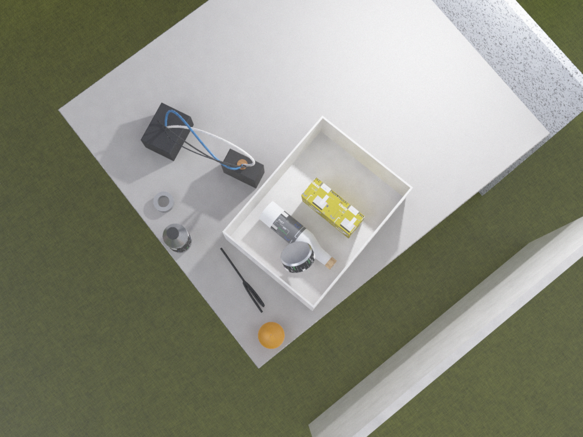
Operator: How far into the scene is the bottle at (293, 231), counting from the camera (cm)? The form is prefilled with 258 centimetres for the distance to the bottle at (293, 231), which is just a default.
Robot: approximately 201 centimetres
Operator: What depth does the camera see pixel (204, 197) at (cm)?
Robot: approximately 209 centimetres
